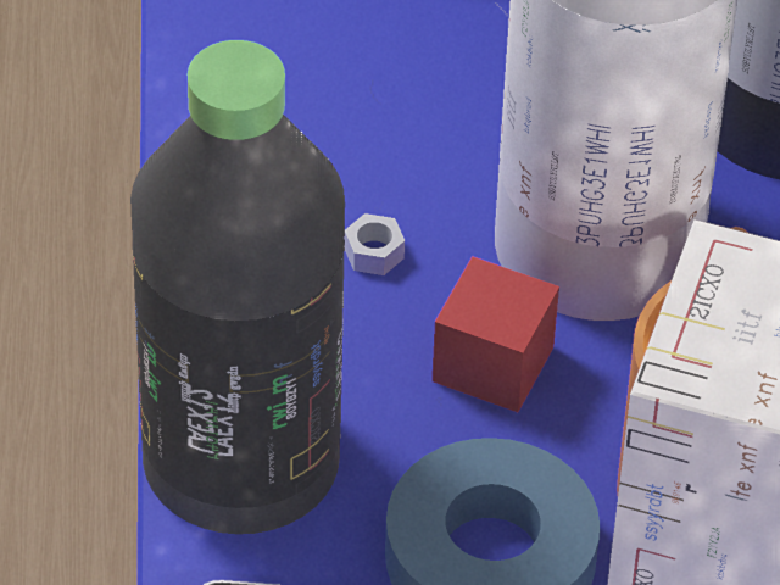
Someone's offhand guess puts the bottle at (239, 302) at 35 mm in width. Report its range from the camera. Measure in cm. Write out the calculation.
Real size ≈ 6.7 cm
Edge pixels: (134, 287), (343, 287)
Apparent size = 343 − 134 = 209 px
Focal length ≈ 3610 px
Distance = focal length × real size ÷ apparent size = 3610 × 6.7 ÷ 209 = 115.7 cm
